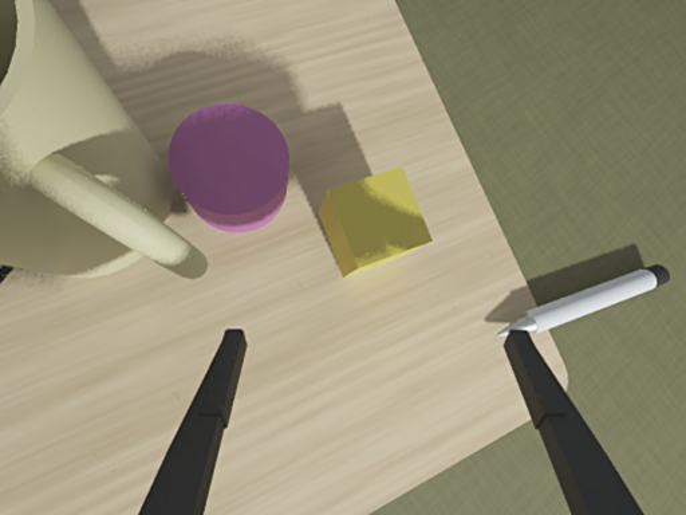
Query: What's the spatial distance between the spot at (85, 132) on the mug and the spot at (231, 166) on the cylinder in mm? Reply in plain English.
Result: approx 60 mm
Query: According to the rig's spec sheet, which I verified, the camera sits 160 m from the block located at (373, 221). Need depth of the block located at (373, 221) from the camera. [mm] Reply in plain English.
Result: That 160 m doesn't fit this picture. I'd estimate 158 mm.
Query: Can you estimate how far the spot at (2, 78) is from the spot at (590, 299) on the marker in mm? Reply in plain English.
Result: Approximately 269 mm.
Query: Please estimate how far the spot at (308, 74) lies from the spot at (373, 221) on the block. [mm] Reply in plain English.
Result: ~97 mm
